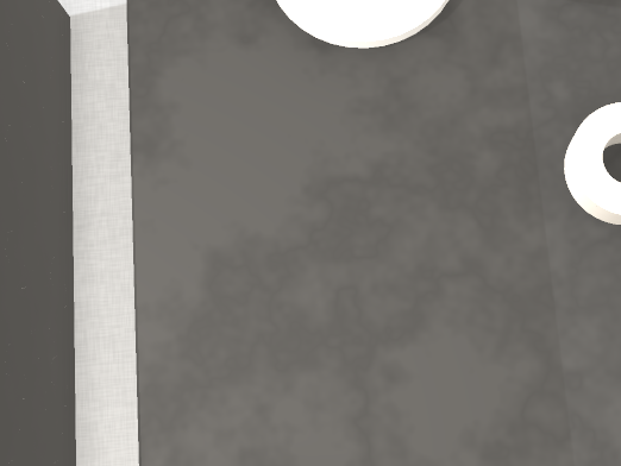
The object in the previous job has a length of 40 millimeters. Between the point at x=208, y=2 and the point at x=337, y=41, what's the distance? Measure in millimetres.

86

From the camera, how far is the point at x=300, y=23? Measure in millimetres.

530

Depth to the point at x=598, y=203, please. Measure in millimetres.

478

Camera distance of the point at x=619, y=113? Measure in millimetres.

490

